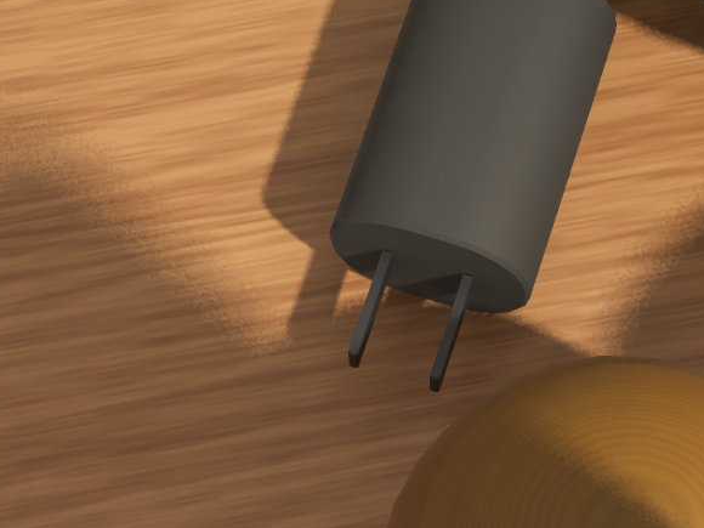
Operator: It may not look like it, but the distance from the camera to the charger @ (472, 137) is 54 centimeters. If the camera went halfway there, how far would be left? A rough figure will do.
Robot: 27 centimeters
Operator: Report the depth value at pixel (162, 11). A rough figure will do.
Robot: About 59 centimeters
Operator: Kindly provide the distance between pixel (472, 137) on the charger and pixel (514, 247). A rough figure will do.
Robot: About 2 centimeters
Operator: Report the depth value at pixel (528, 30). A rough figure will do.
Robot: About 55 centimeters
